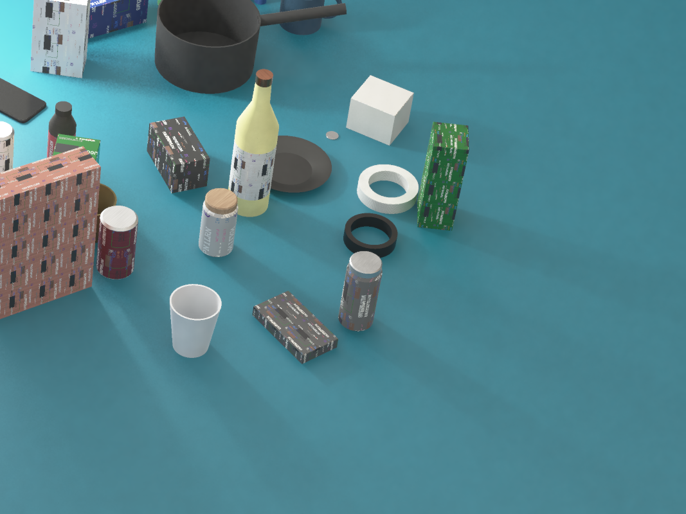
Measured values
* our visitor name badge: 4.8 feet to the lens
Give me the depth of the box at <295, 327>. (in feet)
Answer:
13.5 feet
